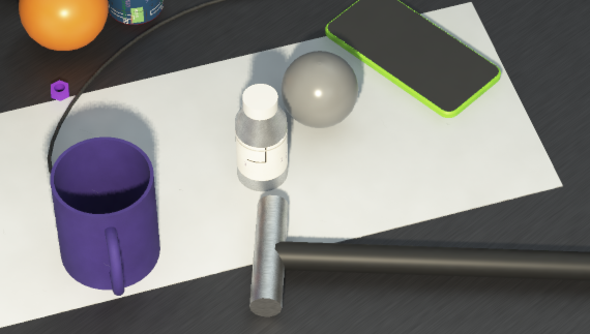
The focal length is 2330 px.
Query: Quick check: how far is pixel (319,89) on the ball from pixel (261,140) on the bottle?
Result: Approximately 0.08 meters.
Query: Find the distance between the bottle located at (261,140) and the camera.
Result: Looks like 1.98 meters.
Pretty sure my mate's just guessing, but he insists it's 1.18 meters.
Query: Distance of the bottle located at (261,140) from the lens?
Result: It's 1.98 meters away.
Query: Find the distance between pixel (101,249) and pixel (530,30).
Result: roughly 0.48 meters
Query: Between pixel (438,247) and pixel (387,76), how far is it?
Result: Around 0.22 meters, point to point.
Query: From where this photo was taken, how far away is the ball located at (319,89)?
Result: I'd estimate 2.03 meters.
